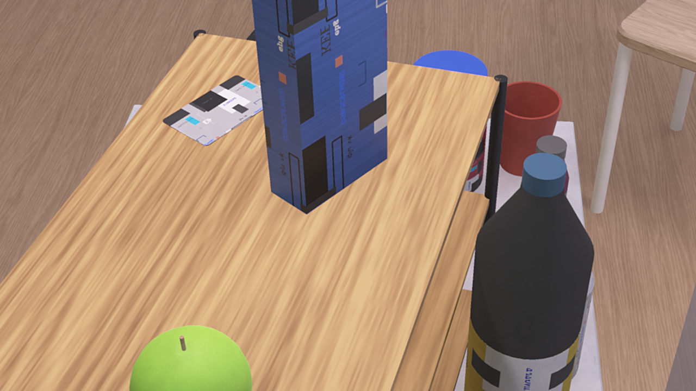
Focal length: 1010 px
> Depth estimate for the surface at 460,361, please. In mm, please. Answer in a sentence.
The distance between the lens and the surface at 460,361 is 962 mm.
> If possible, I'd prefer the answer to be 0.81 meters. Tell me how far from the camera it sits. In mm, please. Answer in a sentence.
In camera coordinates, the surface at 460,361 has a depth of 962 mm.
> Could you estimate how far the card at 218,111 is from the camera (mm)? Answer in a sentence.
Measured from the camera, the card at 218,111 is 832 mm away.
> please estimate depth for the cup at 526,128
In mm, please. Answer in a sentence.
The range from the camera to the cup at 526,128 is 1123 mm.
